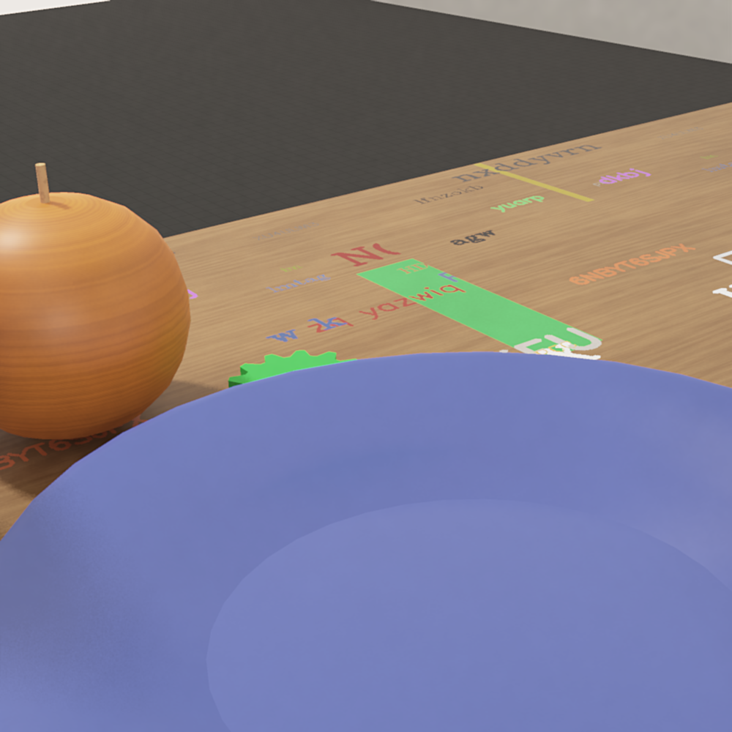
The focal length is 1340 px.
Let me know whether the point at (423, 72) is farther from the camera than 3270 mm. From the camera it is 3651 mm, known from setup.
Yes.
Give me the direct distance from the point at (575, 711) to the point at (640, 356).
Straight line: 177 mm.
